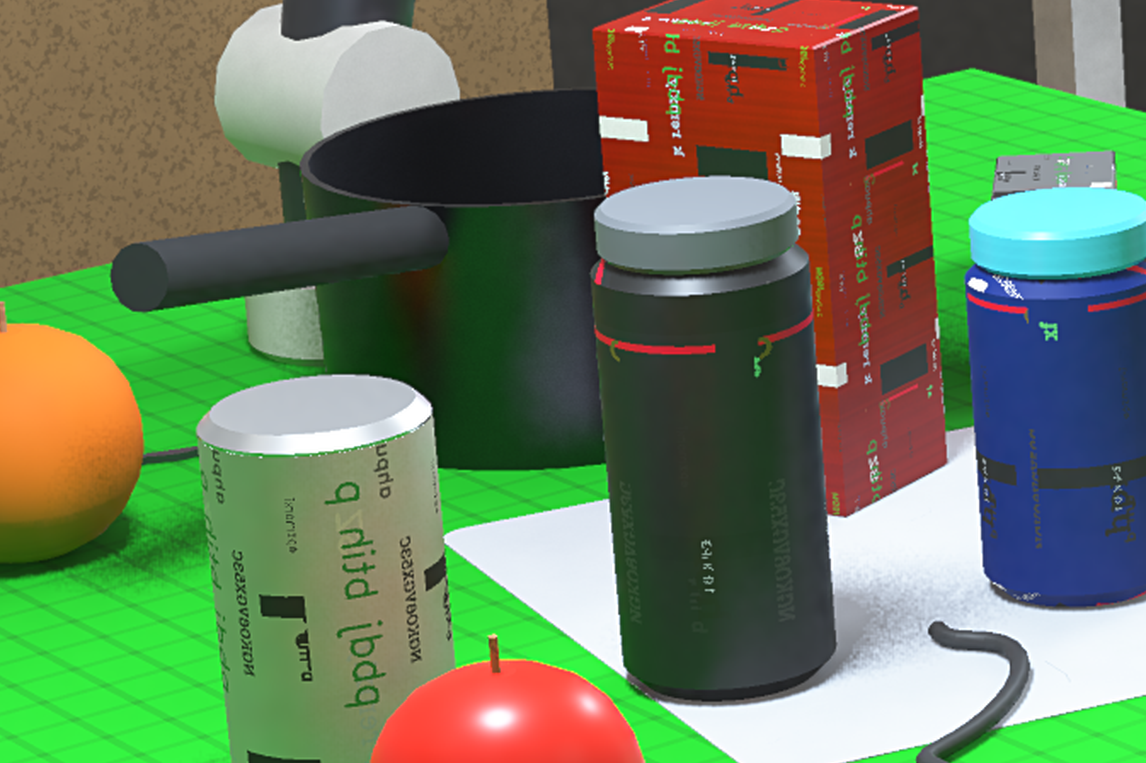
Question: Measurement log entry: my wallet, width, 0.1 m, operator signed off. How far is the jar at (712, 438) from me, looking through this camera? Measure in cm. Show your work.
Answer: Actual size ~ 6.4 cm
Edge pixels: (606, 446), (820, 431)
Size in pixels = sqrt((820 - 606)**2 + (446 - 431)**2) = 215 px
Focal length ~ 5380 px
Depth = focal length * actual size / size in pixels = 5380 * 6.4 / 215 = 160.1 cm
